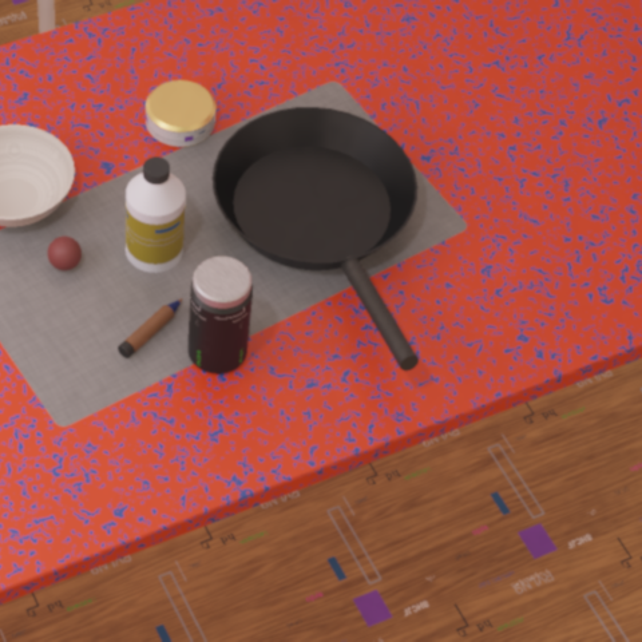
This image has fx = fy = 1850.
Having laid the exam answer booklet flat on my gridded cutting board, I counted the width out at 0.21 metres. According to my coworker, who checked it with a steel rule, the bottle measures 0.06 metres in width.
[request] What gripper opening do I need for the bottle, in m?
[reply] 0.06
